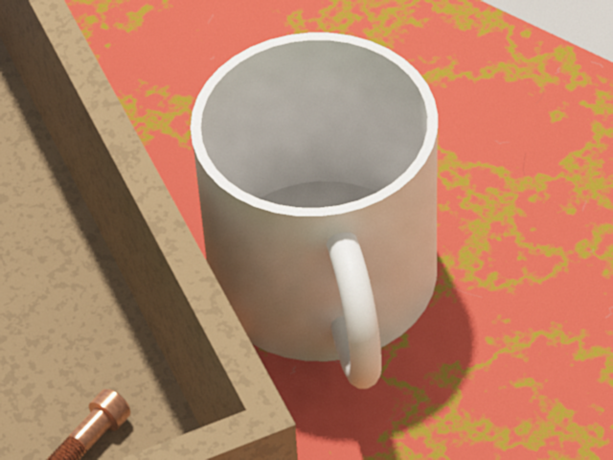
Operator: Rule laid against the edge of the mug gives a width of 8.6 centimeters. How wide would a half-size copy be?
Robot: 4.3 centimeters.
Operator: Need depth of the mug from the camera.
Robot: 93.7 centimeters.
